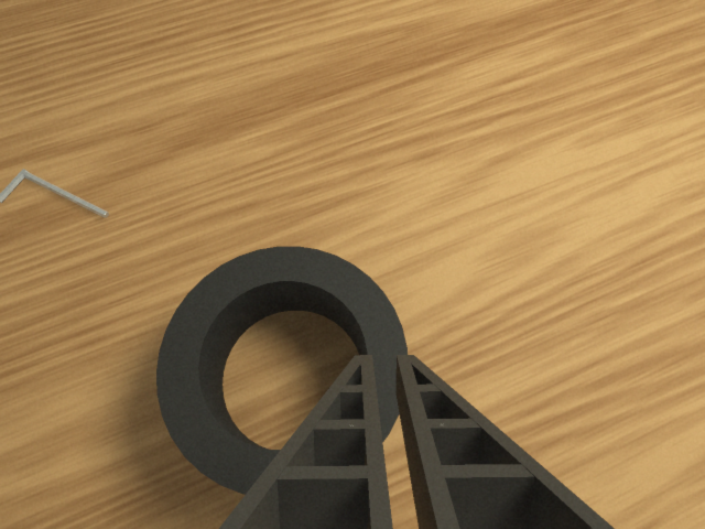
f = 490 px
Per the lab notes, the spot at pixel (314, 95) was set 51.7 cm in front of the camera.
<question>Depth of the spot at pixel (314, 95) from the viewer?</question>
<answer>51.7 cm</answer>
